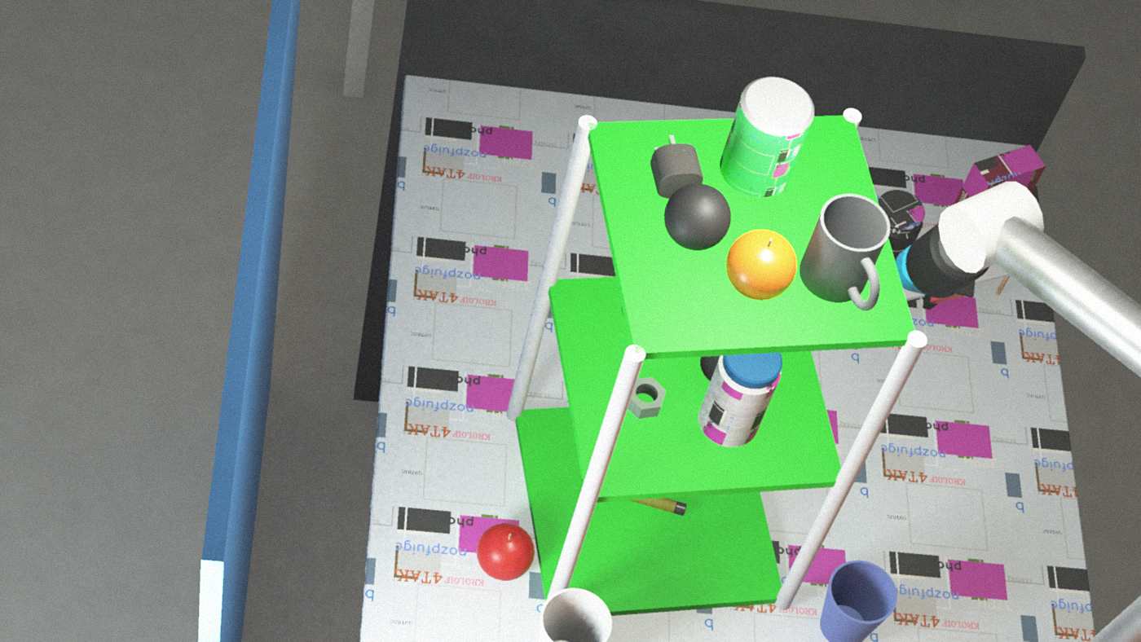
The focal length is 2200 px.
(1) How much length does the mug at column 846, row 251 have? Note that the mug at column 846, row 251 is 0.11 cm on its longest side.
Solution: Roughly 0.11 metres. The 0.11 cm figure must have the wrong number or unit.
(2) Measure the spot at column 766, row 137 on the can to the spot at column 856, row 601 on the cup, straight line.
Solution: approx. 0.72 metres
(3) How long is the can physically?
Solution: approx. 0.13 metres
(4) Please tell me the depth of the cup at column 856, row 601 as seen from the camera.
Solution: approx. 2.63 metres
